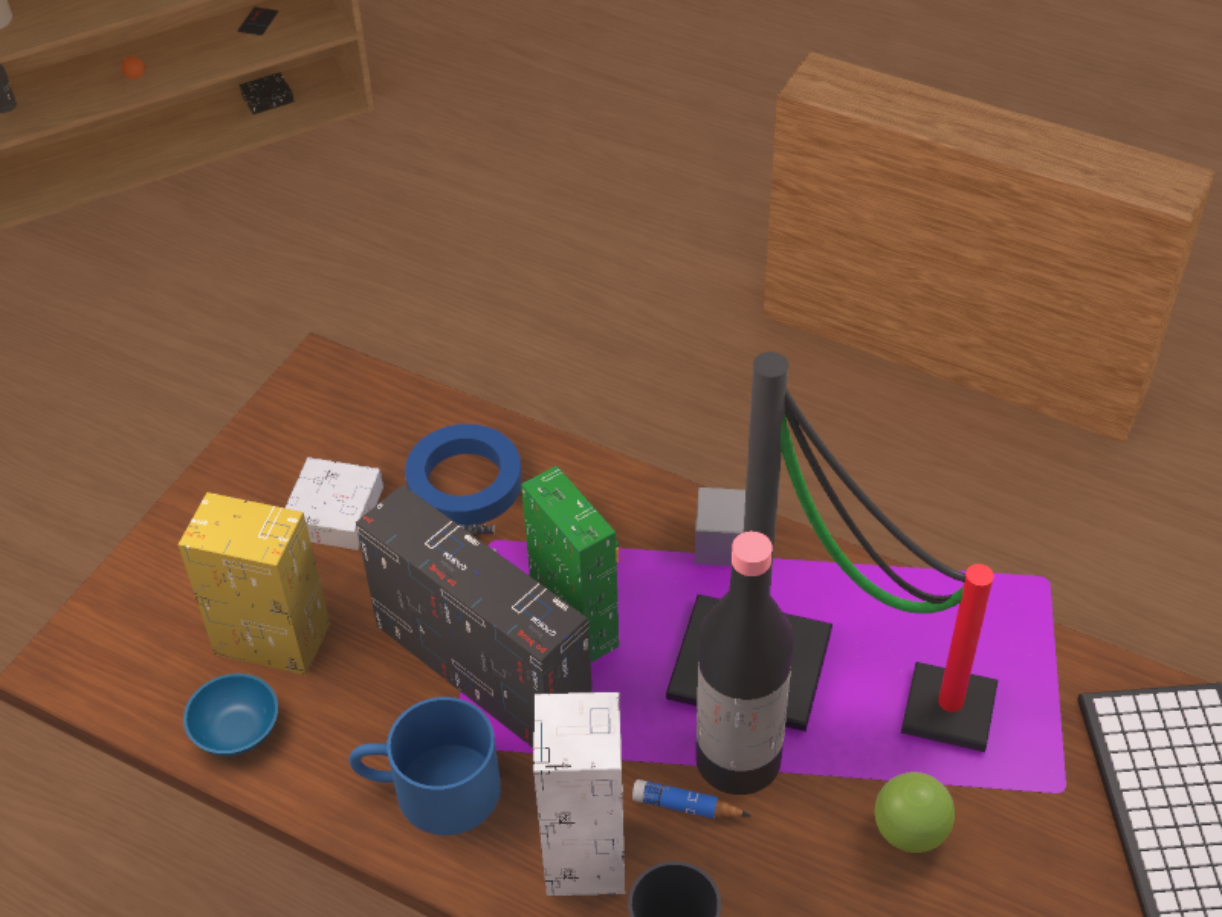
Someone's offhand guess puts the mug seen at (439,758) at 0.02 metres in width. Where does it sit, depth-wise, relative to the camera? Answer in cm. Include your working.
True span ≈ 9.9 cm
Edge pixels: (399, 800), (493, 729)
Span in pixels = √((493 − 399)² + (800 − 729)²) = 118 px
Focal length ≈ 1750 px
Depth = focal length × true span / span in pixels = 1750 × 9.9 / 118 = 146.8 cm
